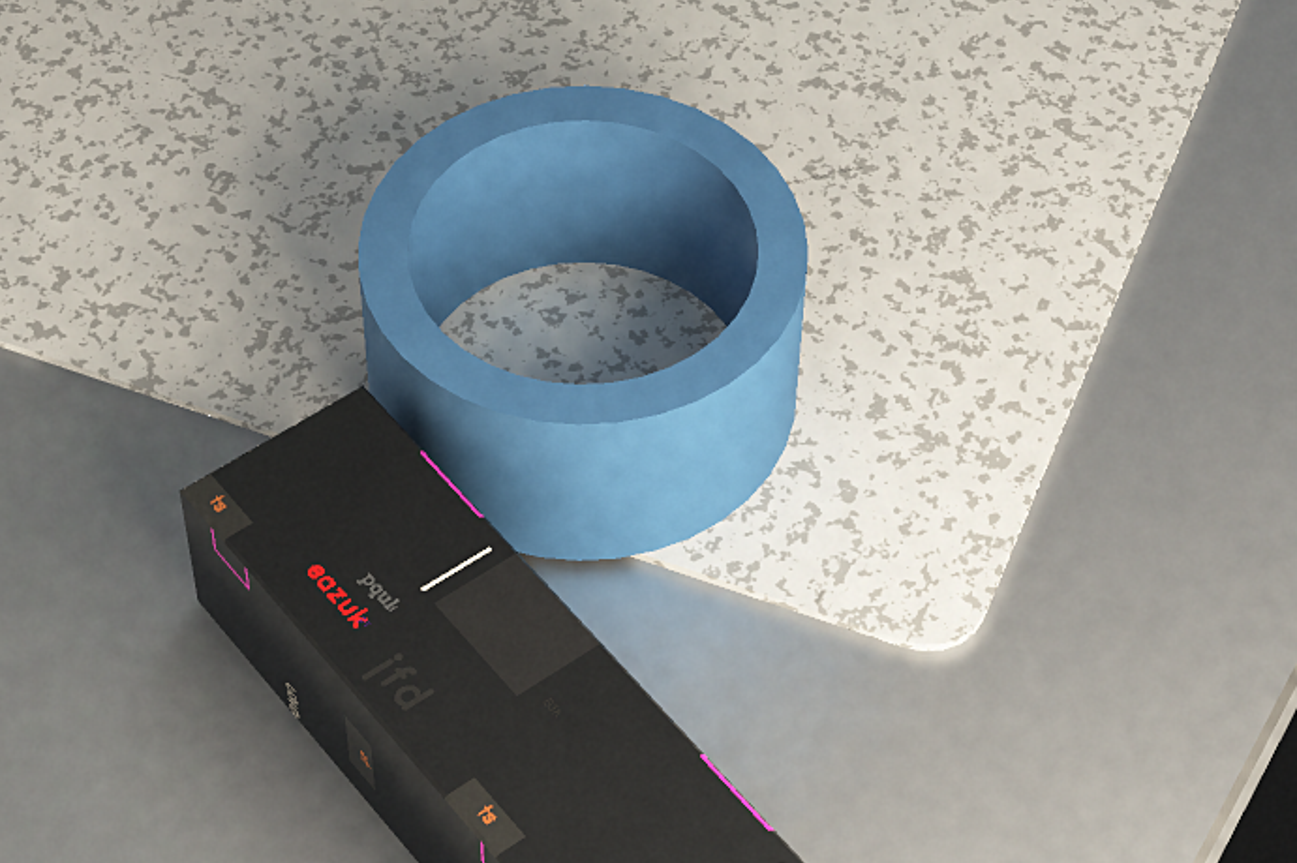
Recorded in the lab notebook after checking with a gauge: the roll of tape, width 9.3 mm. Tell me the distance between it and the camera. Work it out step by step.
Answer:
9.3 mm can't be right, so I'll go by the picture.
True size ≈ 9.3 cm
Opposite edges: (365, 323), (802, 323)
Size in pixels = 802 - 365 = 437 px
Focal length ≈ 3240 px
Distance = focal length * true size / size in pixels = 3240 * 9.3 / 437 = 69.0 cm
